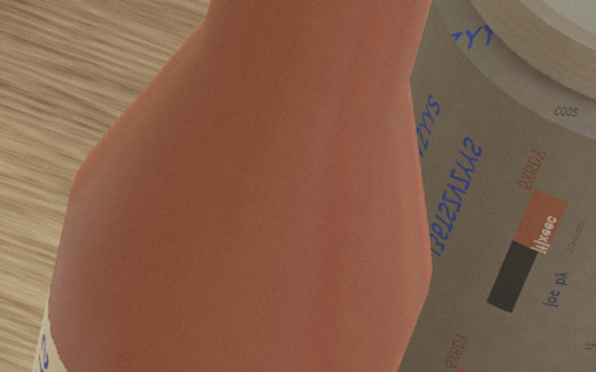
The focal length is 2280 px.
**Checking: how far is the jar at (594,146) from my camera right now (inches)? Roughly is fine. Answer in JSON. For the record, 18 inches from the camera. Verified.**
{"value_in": 18}

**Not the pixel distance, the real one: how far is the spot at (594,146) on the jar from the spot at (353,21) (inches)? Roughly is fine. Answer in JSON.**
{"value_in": 6}

